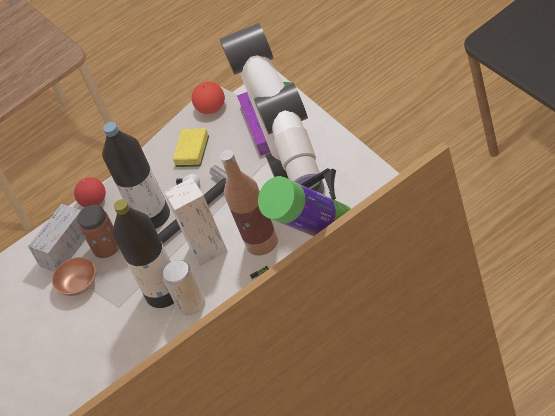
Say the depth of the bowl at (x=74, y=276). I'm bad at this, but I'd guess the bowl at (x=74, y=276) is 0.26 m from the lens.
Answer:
3.74 m.
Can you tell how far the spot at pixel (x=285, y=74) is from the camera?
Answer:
5.21 m.
